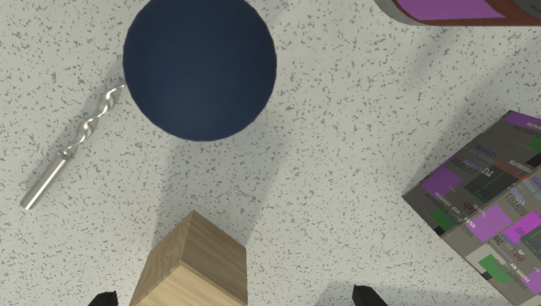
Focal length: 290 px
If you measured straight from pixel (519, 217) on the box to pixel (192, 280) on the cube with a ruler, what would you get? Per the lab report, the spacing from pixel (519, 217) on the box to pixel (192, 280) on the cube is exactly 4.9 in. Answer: 4.9 in
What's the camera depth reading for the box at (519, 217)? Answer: Depth: 4.6 in.
